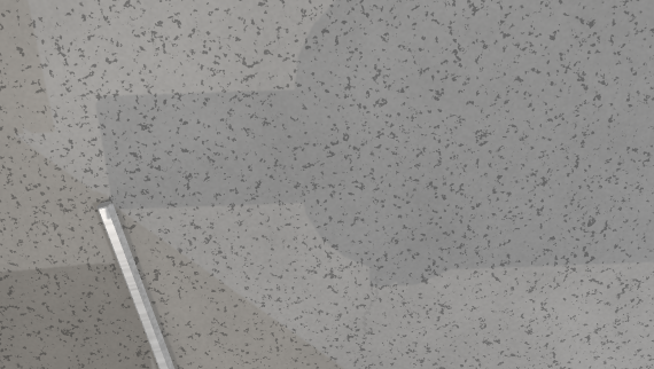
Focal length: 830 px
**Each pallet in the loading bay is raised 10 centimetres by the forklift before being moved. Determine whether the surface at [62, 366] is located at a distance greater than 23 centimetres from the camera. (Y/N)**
N

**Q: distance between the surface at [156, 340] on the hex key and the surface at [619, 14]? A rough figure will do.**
About 11 centimetres

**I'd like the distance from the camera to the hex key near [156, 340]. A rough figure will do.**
About 17 centimetres

